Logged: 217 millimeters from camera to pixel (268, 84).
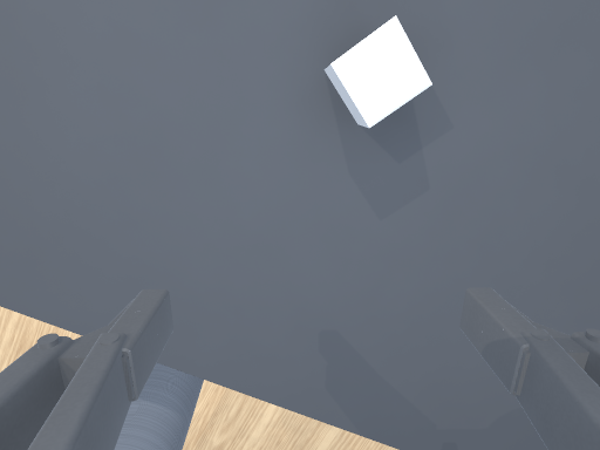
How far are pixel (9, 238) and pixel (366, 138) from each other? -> ~248 millimeters
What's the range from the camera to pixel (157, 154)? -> ~229 millimeters
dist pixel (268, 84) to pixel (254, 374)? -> ~216 millimeters
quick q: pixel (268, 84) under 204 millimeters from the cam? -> no
